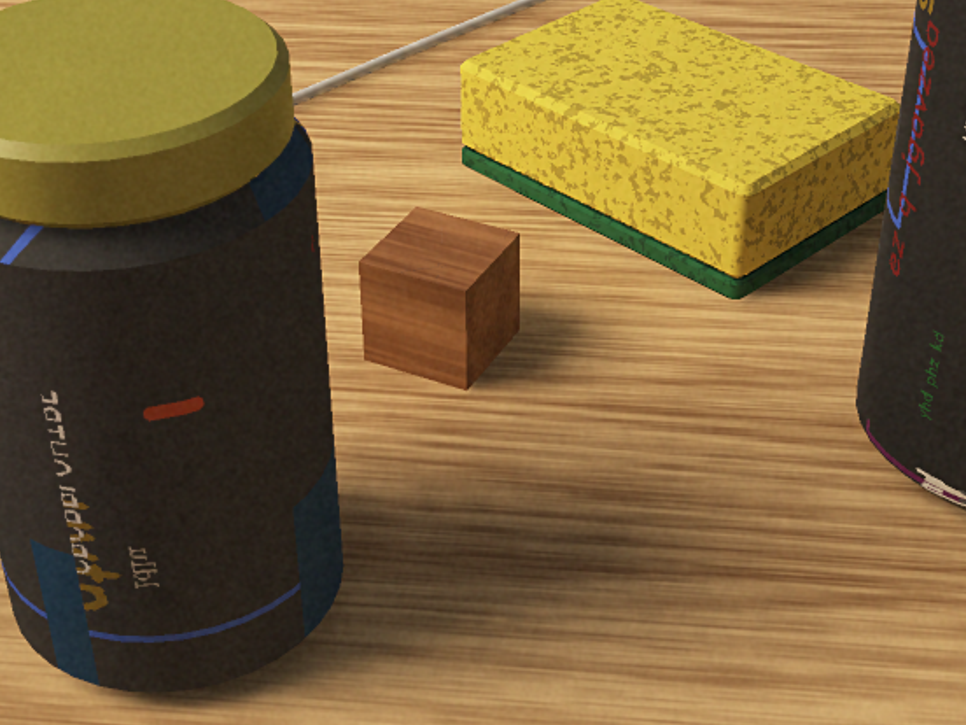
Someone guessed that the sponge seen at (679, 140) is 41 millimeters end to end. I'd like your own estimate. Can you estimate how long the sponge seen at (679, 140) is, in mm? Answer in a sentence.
The overall length of the sponge seen at (679, 140) works out to 120 millimeters.
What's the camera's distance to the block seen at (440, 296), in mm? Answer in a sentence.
Along the camera's viewing axis, the block seen at (440, 296) is 401 millimeters out.
